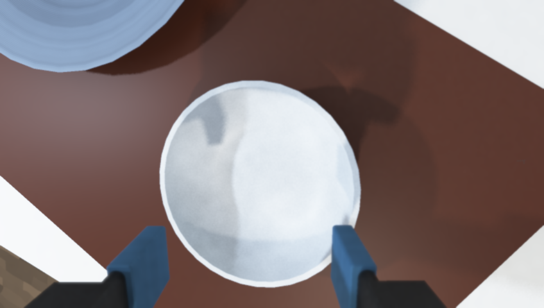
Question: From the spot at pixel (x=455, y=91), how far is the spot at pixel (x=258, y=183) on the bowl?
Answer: About 117 mm

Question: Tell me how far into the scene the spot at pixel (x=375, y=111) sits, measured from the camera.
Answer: About 157 mm

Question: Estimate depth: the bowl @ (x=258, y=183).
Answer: About 176 mm

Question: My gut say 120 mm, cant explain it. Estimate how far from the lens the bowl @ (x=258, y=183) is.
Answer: About 176 mm

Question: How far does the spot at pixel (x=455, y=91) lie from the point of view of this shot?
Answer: About 145 mm

